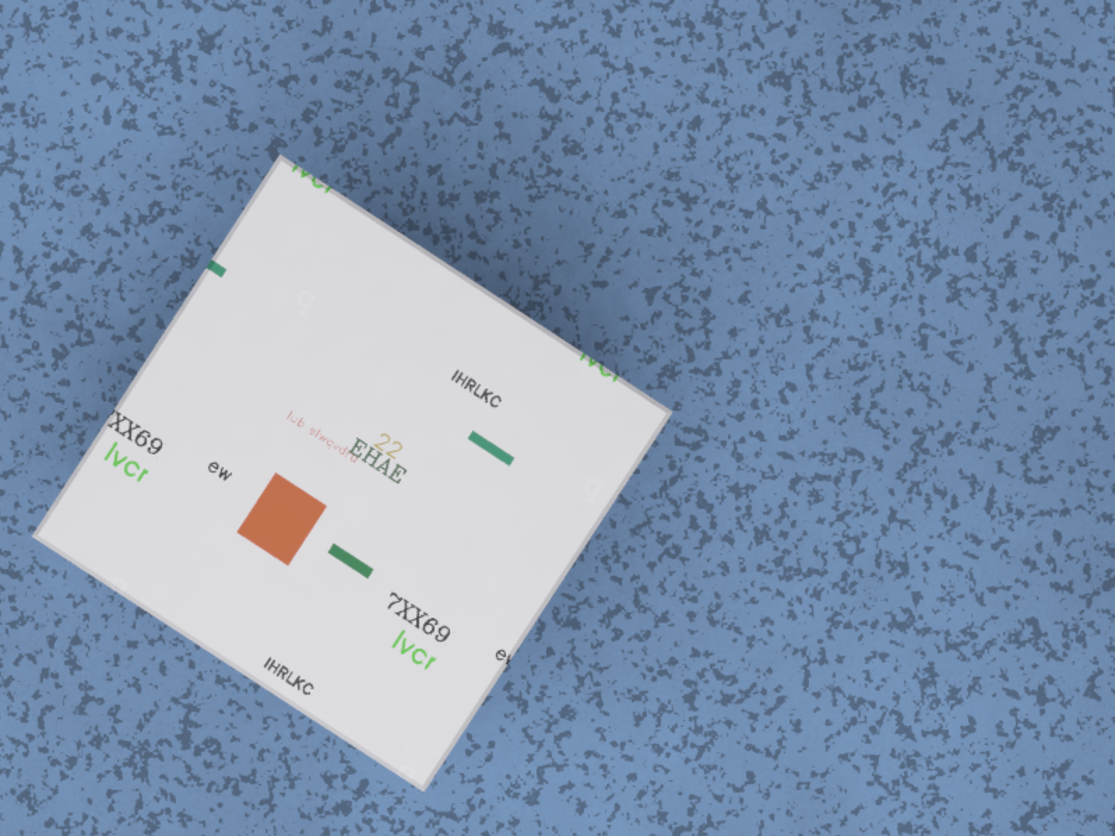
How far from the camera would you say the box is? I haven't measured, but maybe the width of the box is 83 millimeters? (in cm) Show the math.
Actual size ≈ 7.2 cm
Endpoints: (156, 345), (548, 601)
Size in the image = √((548 - 156)² + (601 - 345)²) = 468 px
Focal length ≈ 2080 px
Depth = focal length × actual size / size in the image = 2080 × 7.2 / 468 = 32.0 cm
